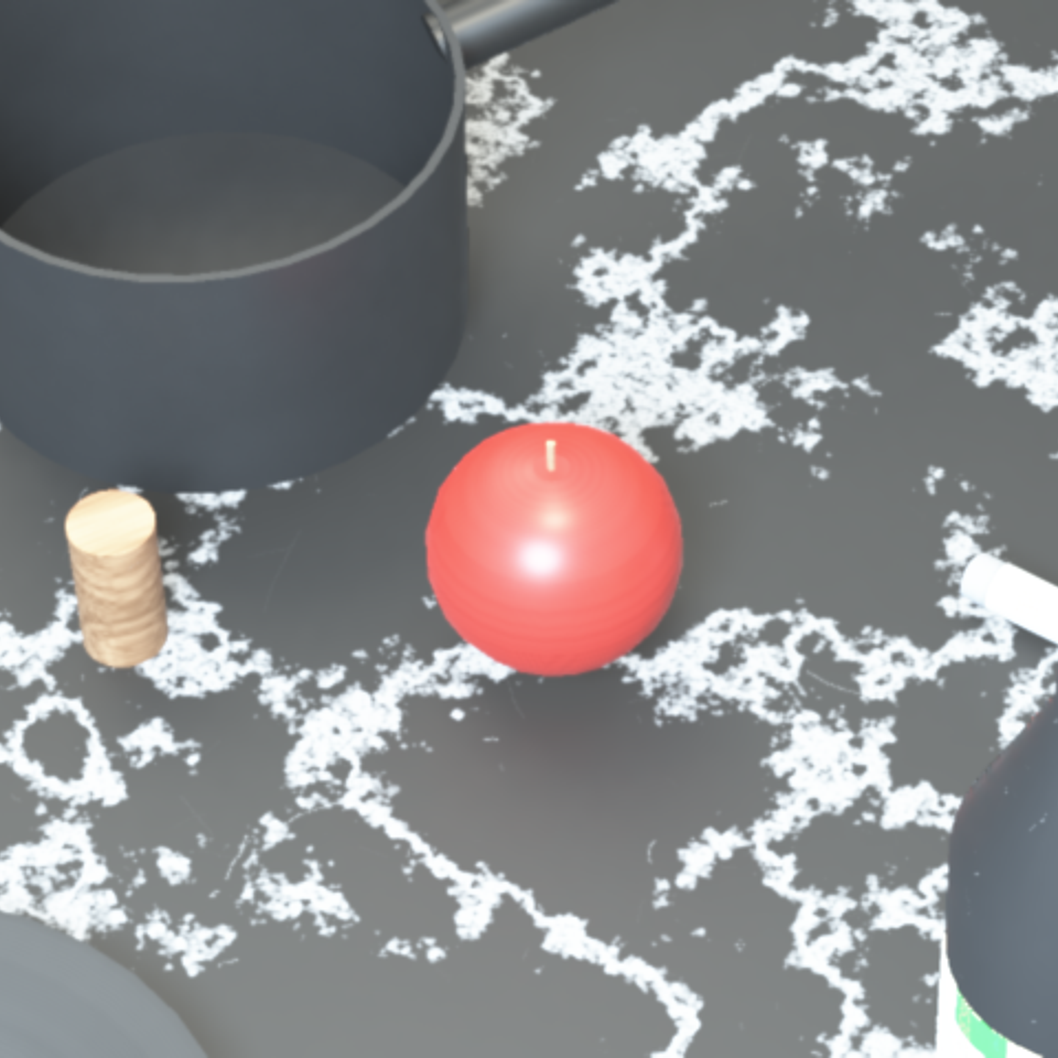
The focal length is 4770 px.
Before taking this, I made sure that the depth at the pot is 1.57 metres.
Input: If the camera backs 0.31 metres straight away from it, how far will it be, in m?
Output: 1.88 metres
